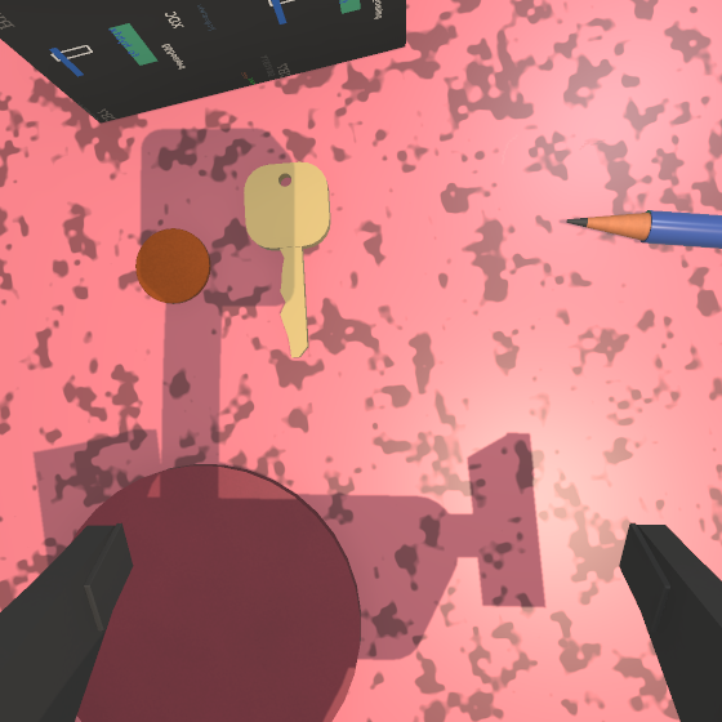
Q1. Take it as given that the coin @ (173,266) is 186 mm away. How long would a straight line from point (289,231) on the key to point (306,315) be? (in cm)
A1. ~2.6 cm

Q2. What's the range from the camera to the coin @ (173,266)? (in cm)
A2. 18.6 cm

